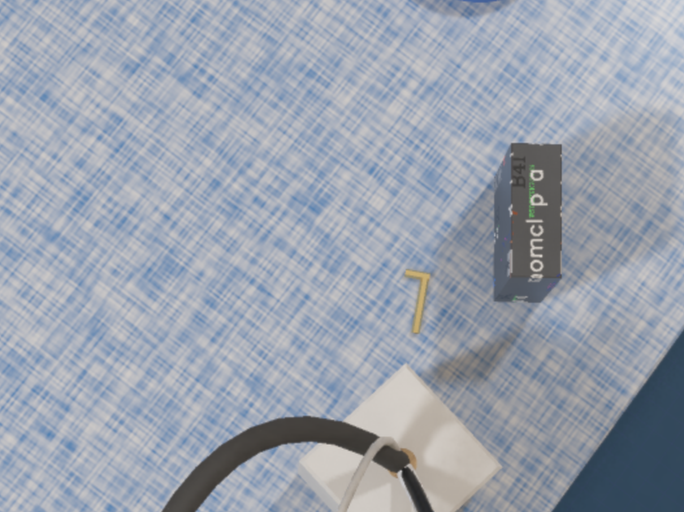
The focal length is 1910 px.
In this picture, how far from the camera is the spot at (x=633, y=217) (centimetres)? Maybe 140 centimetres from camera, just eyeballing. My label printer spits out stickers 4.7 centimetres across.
roughly 111.9 centimetres
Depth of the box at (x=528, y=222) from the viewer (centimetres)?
roughly 102.9 centimetres
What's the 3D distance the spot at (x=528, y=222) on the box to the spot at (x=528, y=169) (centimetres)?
roughly 3 centimetres
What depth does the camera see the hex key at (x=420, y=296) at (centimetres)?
roughly 110.2 centimetres
